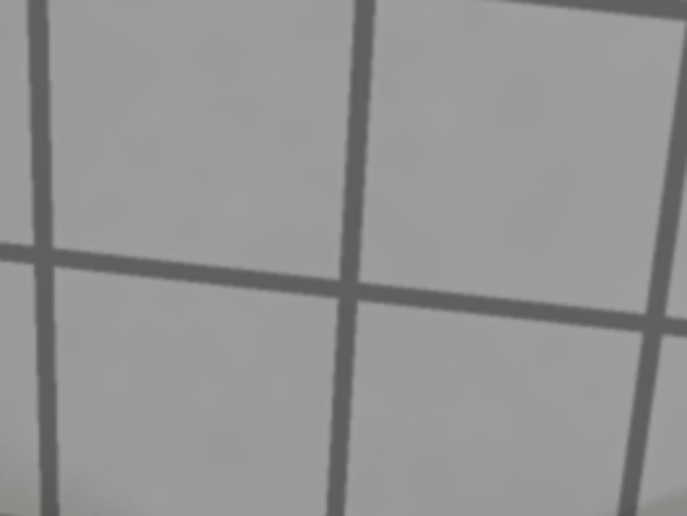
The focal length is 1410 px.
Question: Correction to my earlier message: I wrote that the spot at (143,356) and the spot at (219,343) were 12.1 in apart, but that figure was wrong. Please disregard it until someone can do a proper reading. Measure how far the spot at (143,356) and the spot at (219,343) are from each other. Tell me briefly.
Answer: The 3D distance between the spot at (143,356) and the spot at (219,343) comes to 0.3 in.

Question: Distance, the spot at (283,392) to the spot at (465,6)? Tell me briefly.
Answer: The straight-line distance between the spot at (283,392) and the spot at (465,6) is 1.5 in.

